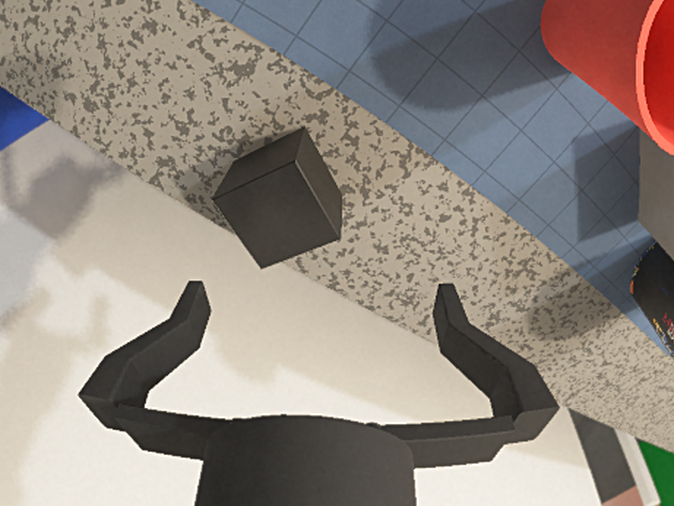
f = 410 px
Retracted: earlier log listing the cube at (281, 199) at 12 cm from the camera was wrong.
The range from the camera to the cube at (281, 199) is 17 cm.
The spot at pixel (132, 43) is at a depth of 16.6 cm.
